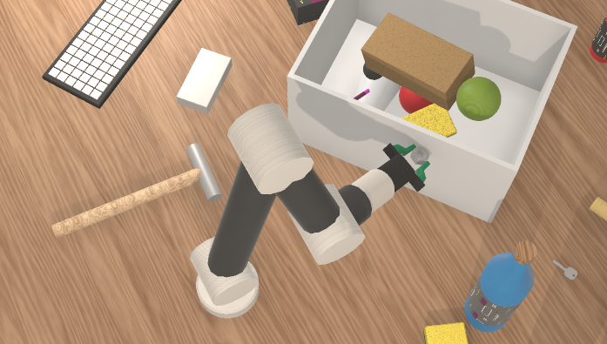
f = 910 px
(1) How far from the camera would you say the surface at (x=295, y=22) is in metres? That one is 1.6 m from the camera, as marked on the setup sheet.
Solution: 1.6 m
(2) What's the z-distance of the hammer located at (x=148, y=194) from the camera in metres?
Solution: 1.44 m
